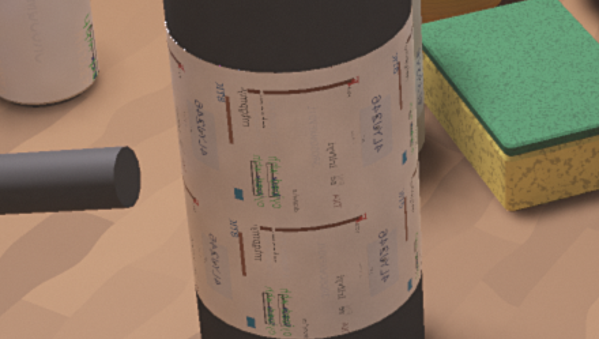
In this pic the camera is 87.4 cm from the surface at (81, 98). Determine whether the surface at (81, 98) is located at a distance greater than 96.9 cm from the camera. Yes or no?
No

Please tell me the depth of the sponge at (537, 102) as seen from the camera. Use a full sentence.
Seen from the camera, the sponge at (537, 102) lies at a depth of 79.2 cm.

